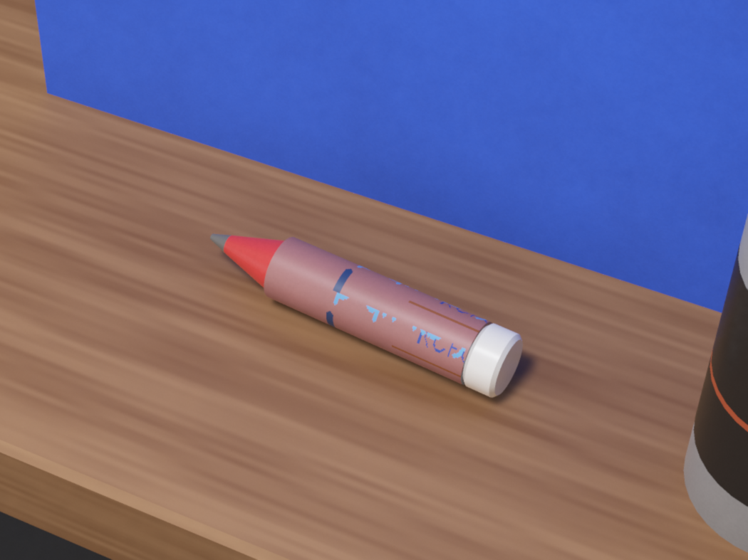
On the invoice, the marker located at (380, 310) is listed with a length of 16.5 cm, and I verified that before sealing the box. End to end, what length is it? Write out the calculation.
Real size ≈ 16.5 cm, as given
No estimate is needed, so the answer is 16.5 cm.
